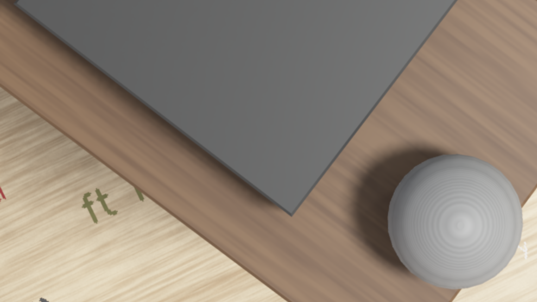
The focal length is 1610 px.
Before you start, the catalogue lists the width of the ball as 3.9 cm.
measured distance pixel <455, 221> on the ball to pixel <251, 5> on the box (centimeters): 8.6
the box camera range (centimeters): 47.1
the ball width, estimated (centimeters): 3.9
